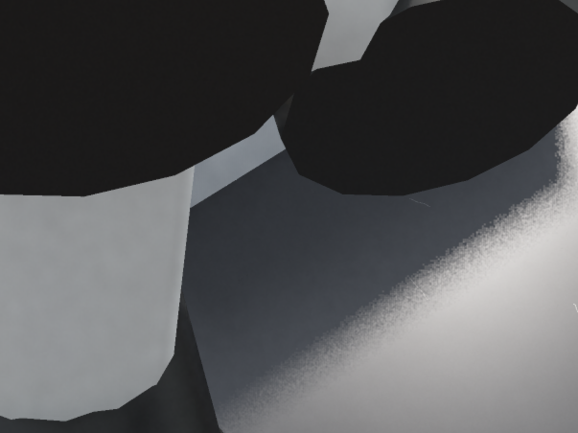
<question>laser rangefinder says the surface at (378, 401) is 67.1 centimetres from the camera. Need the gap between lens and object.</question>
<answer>67.1 centimetres</answer>
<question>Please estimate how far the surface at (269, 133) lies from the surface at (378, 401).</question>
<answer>12.4 centimetres</answer>
